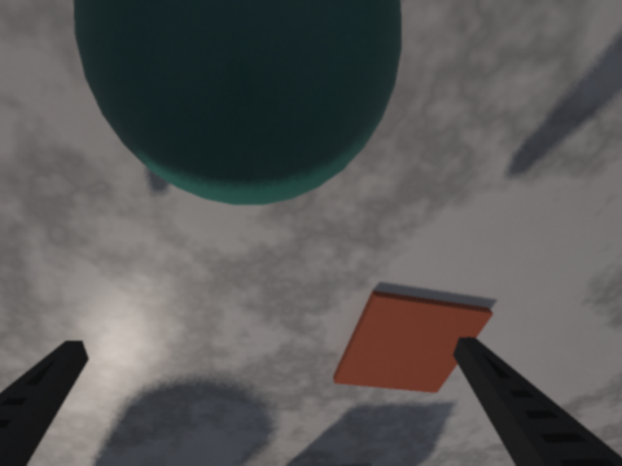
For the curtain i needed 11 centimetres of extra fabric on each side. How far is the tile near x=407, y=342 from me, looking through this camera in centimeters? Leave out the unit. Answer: 14.9
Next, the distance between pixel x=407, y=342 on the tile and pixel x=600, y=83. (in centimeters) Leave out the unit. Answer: 11
